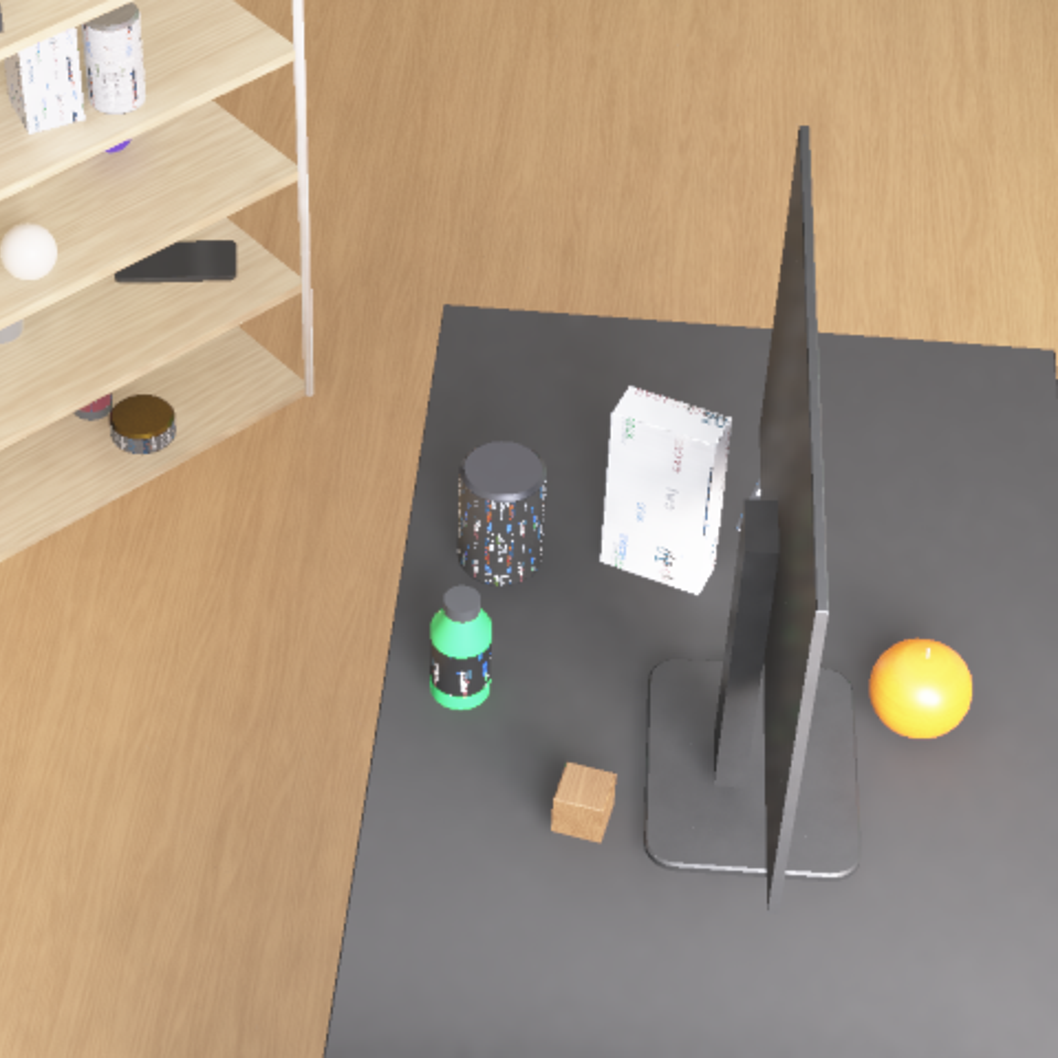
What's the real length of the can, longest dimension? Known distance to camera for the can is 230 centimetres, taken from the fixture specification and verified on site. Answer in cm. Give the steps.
Distance from the camera = 230.0 cm (as stated)
Edge pixels: (502, 441), (502, 585)
Apparent span = 585 - 441 = 144 px
Focal length: about 2690 px
Actual span = distance from the camera * apparent span / focal length = 230.0 * 144 / 2690 = 12.3 cm
